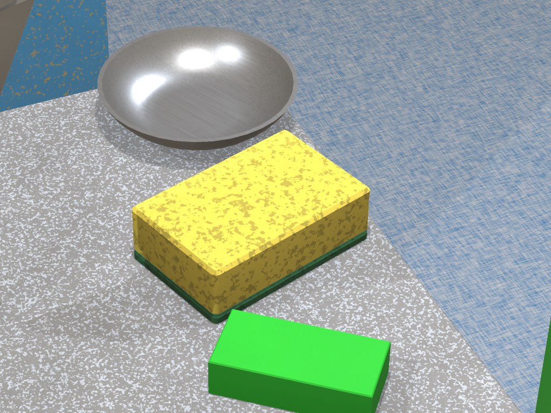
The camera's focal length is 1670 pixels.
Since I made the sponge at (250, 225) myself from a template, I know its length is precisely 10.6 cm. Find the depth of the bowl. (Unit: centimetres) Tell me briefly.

The range from the camera to the bowl is 92.8 cm.

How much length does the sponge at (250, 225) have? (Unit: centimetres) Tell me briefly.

Along its longest axis, the sponge at (250, 225) measures 10.6 cm.

